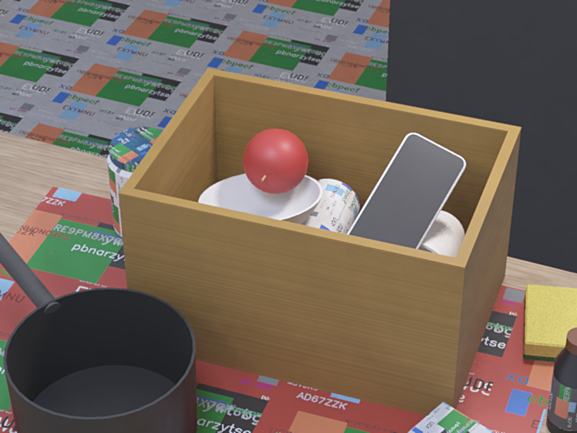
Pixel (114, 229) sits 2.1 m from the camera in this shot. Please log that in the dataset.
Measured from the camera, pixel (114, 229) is 2.1 m away.
